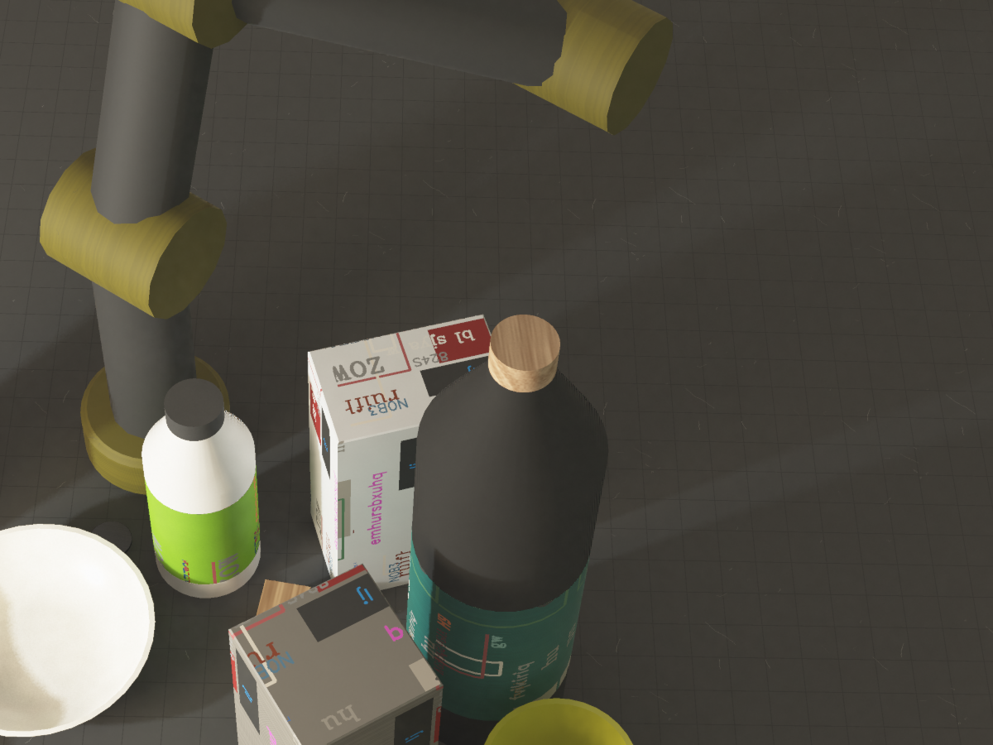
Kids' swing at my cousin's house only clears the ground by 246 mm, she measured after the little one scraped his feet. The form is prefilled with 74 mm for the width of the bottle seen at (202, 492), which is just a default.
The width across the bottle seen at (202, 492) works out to 57 mm.
